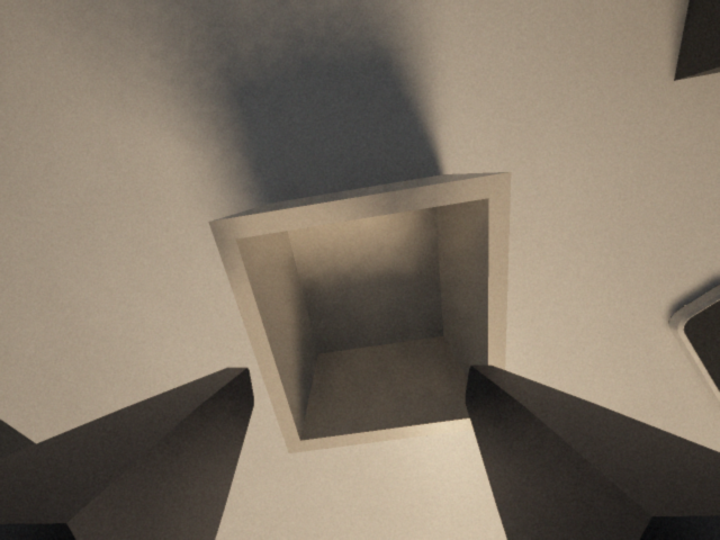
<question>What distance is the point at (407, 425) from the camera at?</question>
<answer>It's roughly 117 millimeters from the lens.</answer>
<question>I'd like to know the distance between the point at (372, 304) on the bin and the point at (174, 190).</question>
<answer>Approximately 128 millimeters.</answer>
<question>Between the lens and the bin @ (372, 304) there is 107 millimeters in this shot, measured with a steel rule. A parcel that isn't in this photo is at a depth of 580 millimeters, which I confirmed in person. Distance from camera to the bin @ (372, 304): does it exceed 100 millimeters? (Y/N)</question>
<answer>Y.</answer>
